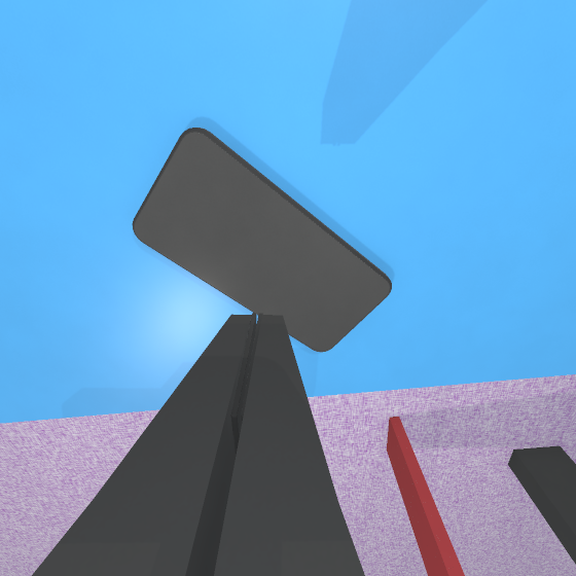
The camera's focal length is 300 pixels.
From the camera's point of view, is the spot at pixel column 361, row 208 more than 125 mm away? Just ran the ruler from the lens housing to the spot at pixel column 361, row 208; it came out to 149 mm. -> yes
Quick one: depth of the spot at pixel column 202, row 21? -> 115 mm
